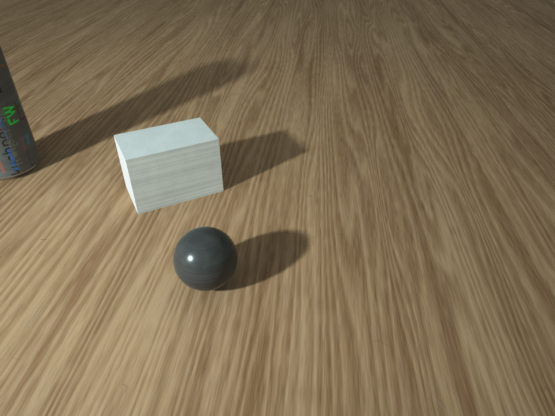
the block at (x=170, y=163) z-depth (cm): 34
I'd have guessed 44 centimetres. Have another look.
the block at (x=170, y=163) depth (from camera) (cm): 34
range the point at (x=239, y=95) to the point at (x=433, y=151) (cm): 24
